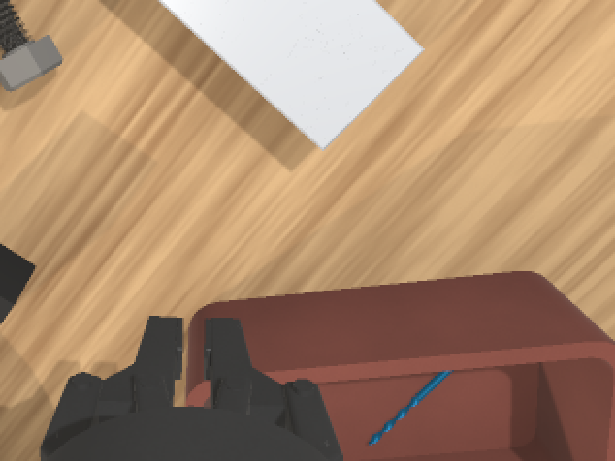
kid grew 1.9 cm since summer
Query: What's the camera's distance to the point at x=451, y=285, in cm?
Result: 32.3 cm
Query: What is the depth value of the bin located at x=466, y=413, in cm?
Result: 35.9 cm
